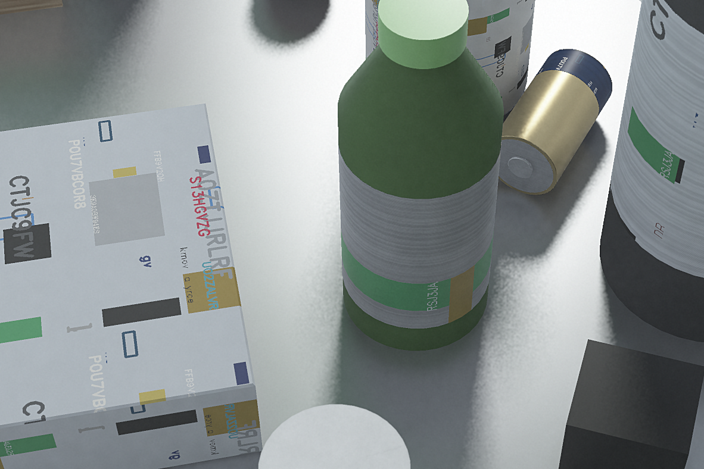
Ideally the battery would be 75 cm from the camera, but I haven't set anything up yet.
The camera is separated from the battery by 63.8 cm.
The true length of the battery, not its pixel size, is 6.8 cm.
